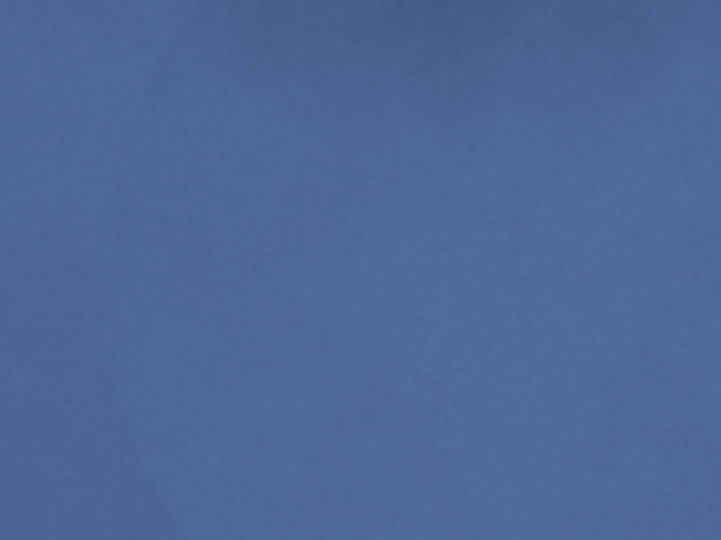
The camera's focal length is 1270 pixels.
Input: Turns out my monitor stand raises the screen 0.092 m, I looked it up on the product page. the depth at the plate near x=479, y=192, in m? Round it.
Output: About 0.21 m
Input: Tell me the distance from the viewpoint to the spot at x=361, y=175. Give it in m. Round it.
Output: About 0.21 m
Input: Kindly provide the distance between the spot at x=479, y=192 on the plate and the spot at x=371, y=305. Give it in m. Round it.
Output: About 0.03 m
